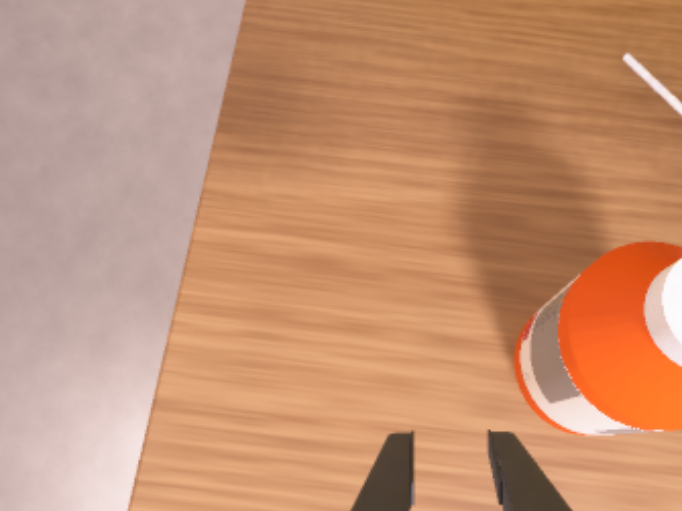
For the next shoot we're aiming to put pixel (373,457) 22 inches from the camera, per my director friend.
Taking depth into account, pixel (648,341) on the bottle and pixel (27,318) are 47.1 inches apart.
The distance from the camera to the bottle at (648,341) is 7.3 inches.
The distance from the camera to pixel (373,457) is 11.5 inches.
